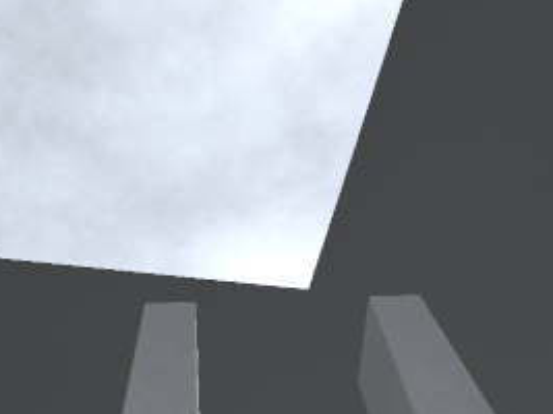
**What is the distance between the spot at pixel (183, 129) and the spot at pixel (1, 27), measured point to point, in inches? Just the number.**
3.6

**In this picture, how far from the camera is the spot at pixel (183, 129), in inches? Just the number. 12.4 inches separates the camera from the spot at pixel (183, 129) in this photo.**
12.4

